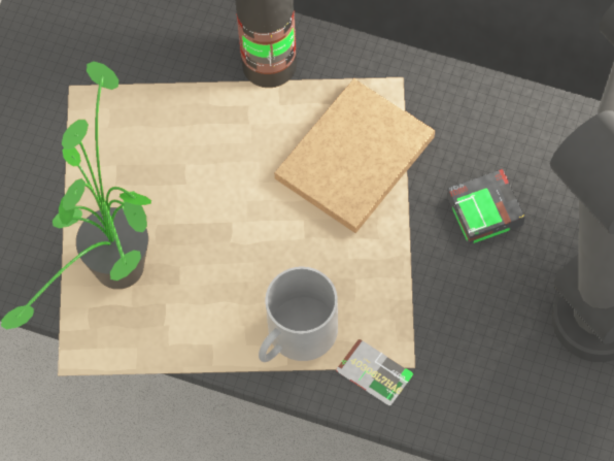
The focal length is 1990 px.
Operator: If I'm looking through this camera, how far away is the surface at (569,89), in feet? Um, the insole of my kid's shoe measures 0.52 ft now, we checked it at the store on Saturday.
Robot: 9.9 ft.
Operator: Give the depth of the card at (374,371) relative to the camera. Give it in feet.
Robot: 8.5 ft.
